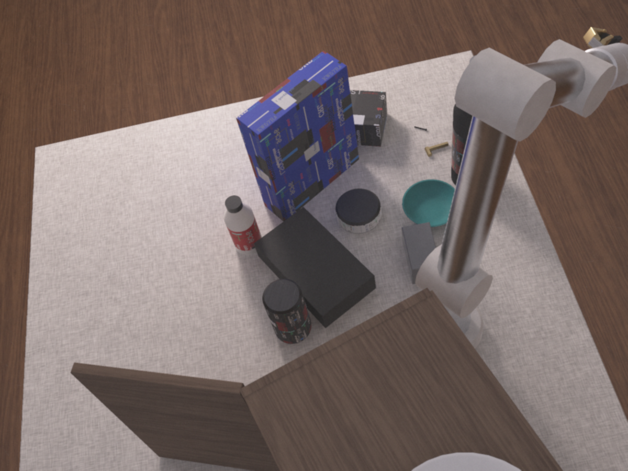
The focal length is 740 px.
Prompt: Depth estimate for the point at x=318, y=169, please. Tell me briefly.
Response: 1.41m from the camera.

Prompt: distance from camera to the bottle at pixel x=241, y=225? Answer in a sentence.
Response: The depth is 1.33m.

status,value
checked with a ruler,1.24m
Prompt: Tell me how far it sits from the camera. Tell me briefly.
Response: According to the information above, 1.24m.

